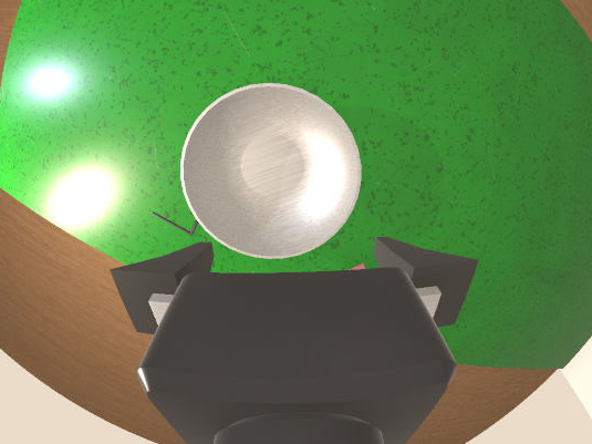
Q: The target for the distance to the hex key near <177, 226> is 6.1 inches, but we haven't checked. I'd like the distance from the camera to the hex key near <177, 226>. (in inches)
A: Roughly 12.2 inches from the viewpoint.
